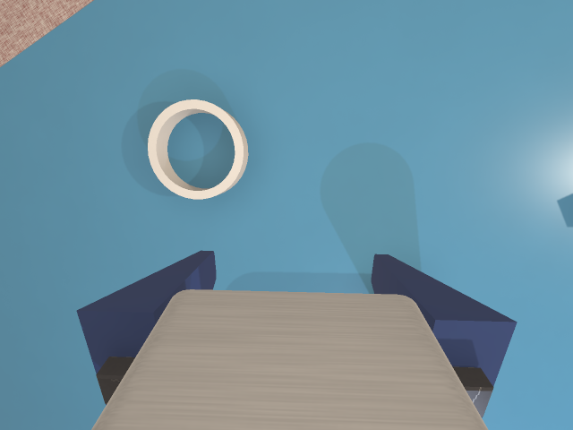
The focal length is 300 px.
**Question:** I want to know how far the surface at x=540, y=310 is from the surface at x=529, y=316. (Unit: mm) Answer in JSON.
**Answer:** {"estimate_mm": 12}

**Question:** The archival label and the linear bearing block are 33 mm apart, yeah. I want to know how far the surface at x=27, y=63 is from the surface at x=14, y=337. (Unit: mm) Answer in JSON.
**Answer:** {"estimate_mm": 312}

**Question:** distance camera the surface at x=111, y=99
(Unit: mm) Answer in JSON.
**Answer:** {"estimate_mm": 305}

